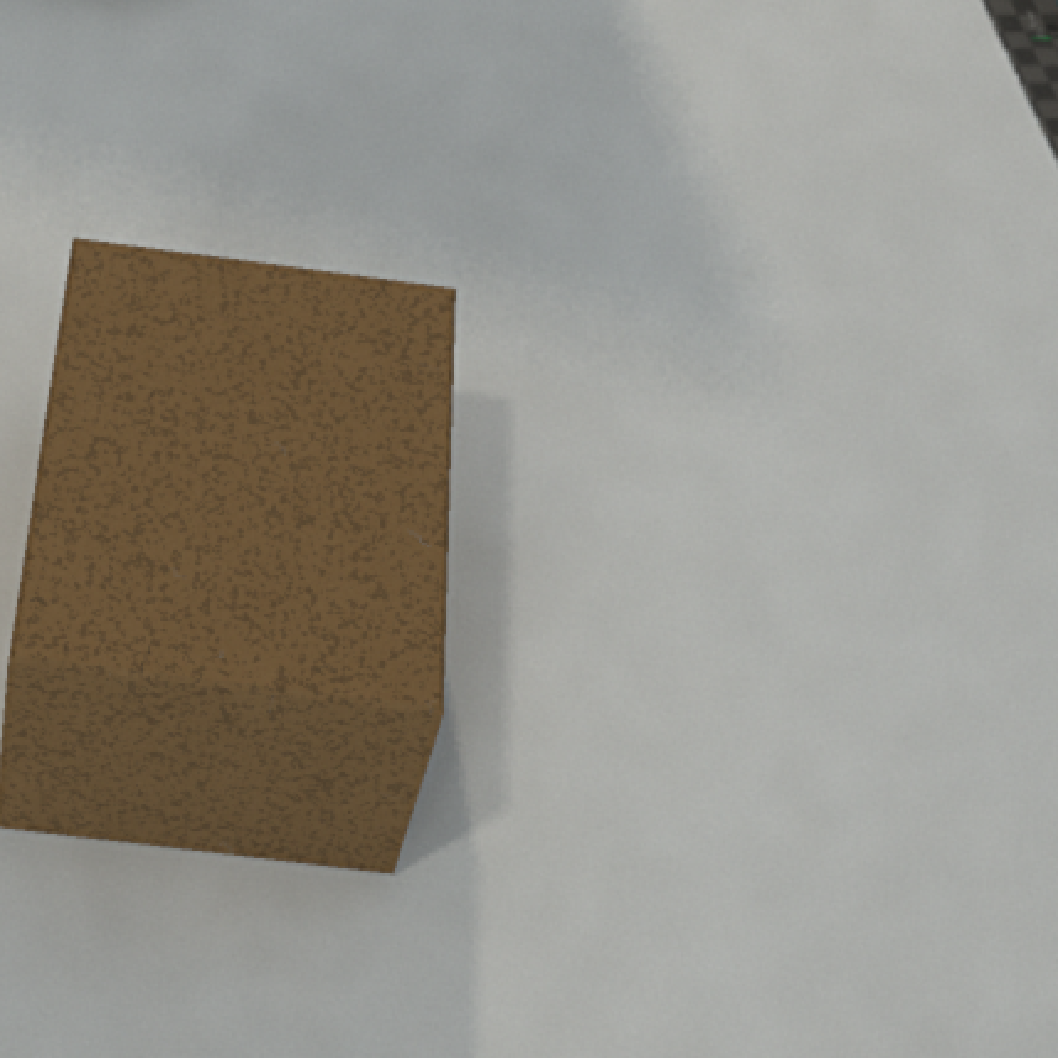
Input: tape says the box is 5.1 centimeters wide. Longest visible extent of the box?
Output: roughly 7.7 centimeters
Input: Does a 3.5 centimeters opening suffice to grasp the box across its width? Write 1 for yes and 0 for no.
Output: 0
